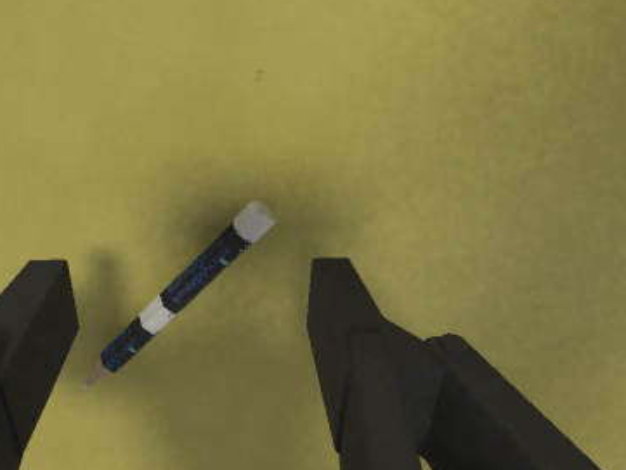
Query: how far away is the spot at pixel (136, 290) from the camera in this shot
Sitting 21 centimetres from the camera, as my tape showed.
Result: From what you told me, 21 centimetres.
